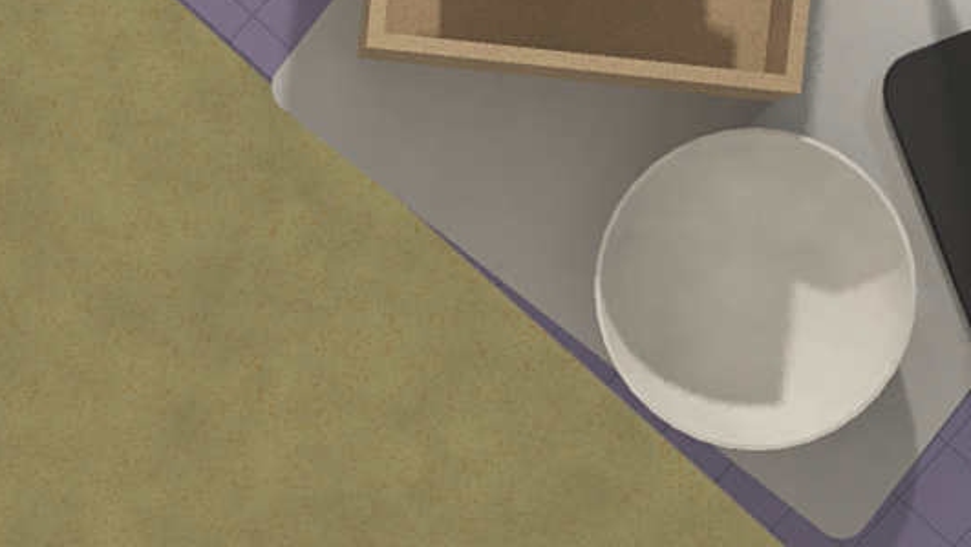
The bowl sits 3.4 meters from the camera.
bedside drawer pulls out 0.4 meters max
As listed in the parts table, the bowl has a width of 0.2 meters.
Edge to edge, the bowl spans 0.2 meters.
